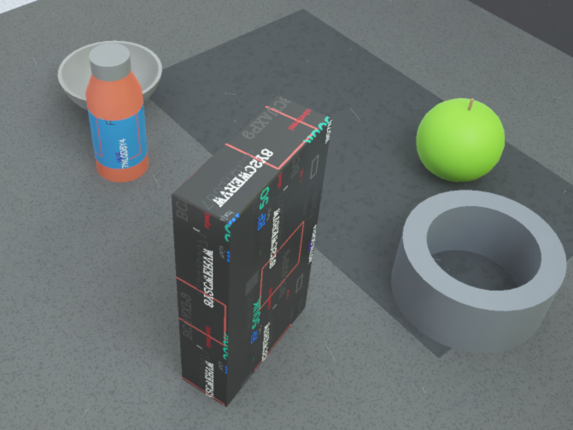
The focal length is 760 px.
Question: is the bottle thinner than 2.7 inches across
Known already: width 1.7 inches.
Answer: Yes.

